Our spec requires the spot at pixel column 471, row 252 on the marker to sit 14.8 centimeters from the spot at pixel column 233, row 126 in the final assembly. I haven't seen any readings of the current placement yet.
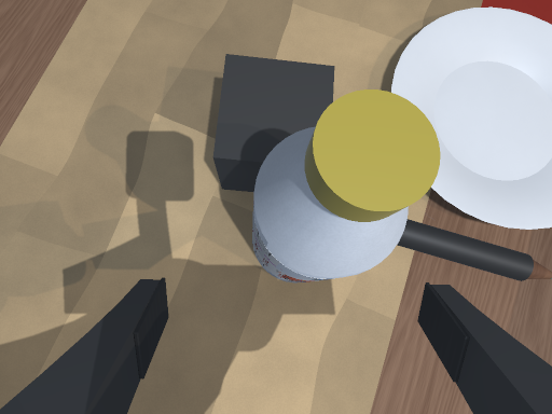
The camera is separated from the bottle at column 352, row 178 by 8.1 centimeters.
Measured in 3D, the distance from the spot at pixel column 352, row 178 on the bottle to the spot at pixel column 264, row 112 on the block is 11.7 centimeters.
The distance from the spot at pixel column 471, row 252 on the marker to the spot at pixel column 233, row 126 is 16.2 centimeters.
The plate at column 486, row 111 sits 26 centimeters from the camera.
